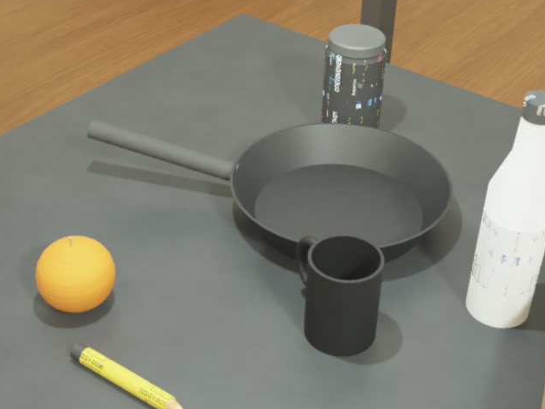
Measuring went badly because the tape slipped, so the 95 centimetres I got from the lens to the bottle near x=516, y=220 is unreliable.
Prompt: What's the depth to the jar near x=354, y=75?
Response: 103 centimetres

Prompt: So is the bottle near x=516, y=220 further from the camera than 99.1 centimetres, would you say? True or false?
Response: false

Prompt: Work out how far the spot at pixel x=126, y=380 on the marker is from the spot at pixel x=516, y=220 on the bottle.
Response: 36.3 centimetres

